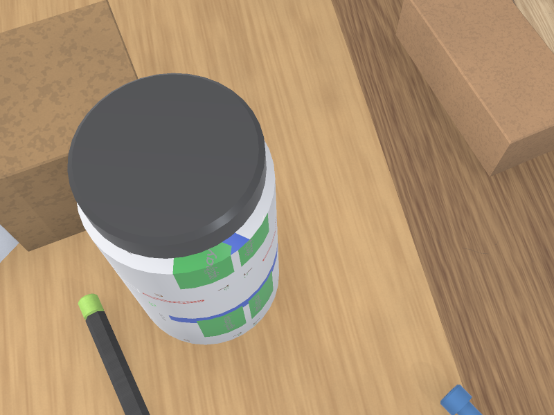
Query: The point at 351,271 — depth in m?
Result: 0.32
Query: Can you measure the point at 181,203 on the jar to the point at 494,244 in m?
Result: 0.19
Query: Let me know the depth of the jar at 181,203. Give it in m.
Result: 0.19
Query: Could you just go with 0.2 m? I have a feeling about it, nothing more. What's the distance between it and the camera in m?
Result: 0.19
